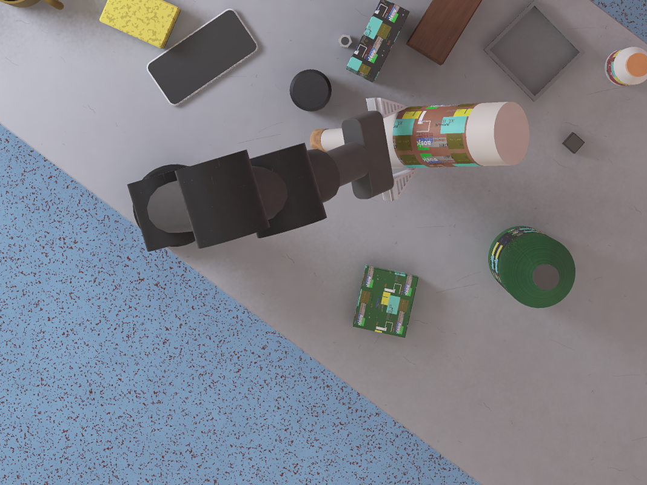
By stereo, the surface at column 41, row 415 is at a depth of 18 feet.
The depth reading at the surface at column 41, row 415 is 18 feet.
